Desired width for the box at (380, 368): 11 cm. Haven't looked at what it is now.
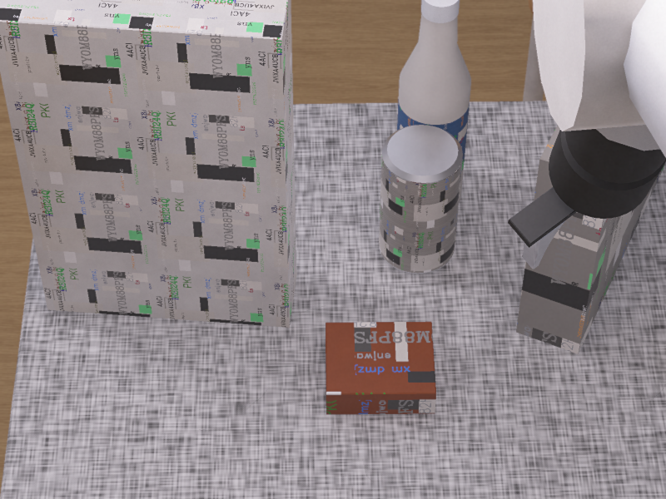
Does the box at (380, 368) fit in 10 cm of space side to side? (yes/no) Yes.
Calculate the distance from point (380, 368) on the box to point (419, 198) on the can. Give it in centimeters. 14 cm.
